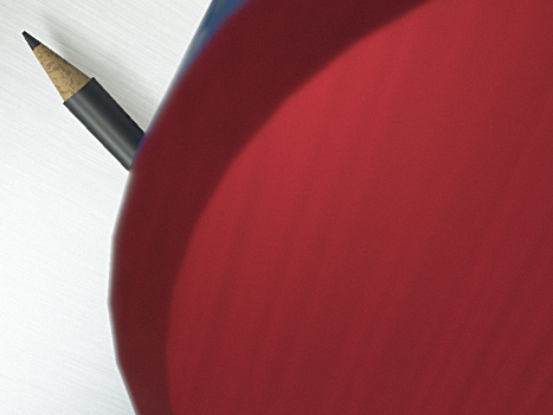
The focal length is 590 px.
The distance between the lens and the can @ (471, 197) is 2.9 cm.
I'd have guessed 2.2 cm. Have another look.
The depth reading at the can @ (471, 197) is 2.9 cm.
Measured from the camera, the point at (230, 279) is 3.1 cm away.
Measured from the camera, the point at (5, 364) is 20.3 cm away.
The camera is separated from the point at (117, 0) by 15.1 cm.
